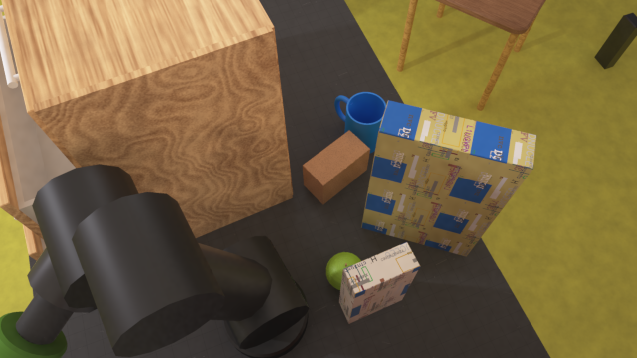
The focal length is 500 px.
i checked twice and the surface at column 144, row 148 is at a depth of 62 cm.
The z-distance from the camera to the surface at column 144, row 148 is 62 cm.
